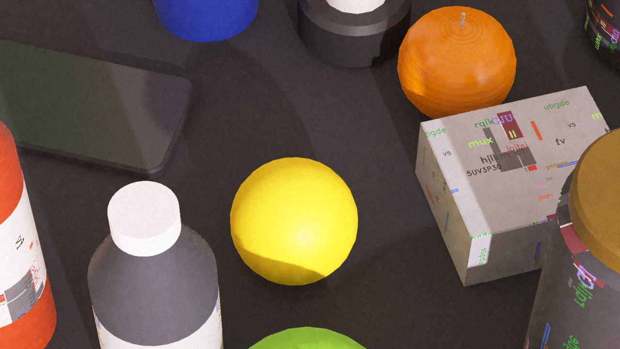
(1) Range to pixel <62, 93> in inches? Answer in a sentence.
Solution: It's roughly 32.9 inches from the lens.
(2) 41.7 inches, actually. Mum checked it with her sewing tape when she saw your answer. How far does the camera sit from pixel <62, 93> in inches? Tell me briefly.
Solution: Depth: 41.7 inches.
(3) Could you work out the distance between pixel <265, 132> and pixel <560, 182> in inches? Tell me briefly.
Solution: 8.9 inches
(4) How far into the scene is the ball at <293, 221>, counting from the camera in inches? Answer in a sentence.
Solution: The depth is 35.8 inches.
